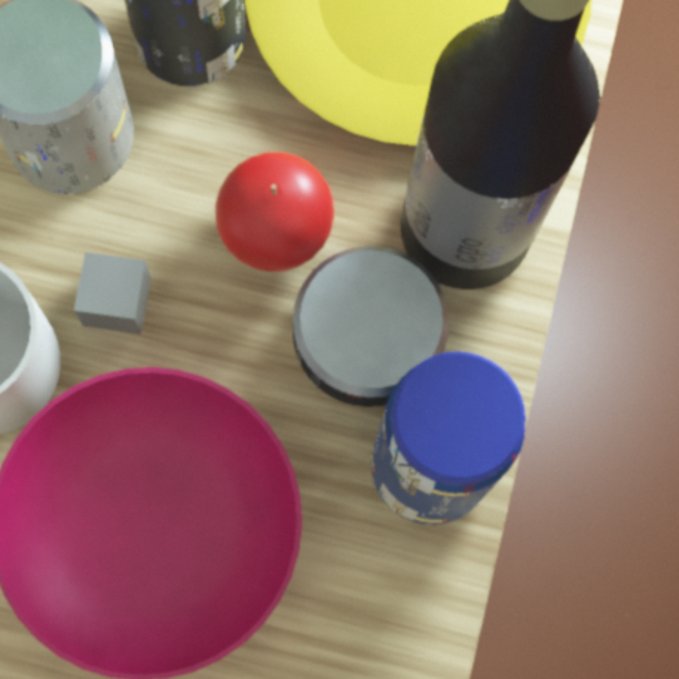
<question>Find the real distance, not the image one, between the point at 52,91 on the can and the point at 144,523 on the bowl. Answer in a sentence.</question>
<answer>My estimate is 23.5 cm.</answer>
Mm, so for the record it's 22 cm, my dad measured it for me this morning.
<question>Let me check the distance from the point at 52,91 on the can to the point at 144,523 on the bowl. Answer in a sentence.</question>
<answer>It comes to 22 cm.</answer>
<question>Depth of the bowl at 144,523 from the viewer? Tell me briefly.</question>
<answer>Depth: 72.3 cm.</answer>
